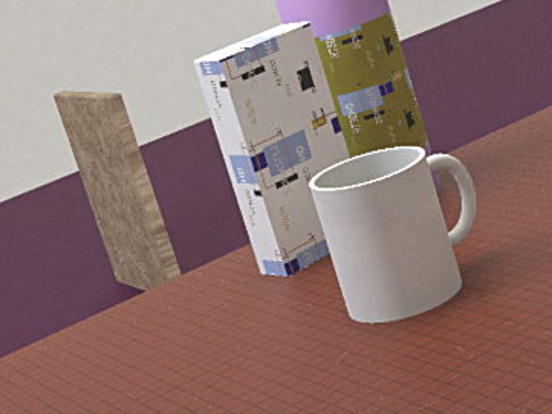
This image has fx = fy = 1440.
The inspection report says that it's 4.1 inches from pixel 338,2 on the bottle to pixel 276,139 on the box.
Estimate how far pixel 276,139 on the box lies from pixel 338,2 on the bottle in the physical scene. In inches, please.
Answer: 4.1 inches
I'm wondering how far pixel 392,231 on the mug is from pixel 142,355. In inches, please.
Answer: 6.9 inches
